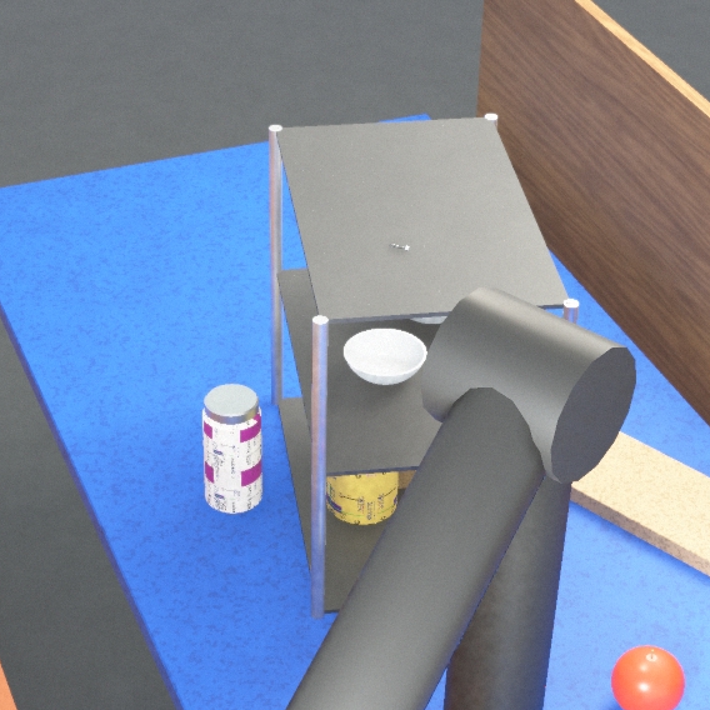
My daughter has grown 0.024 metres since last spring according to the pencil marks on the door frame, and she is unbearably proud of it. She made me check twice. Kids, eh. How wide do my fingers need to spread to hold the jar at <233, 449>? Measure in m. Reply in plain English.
The true width of the jar at <233, 449> is 0.06 metres.
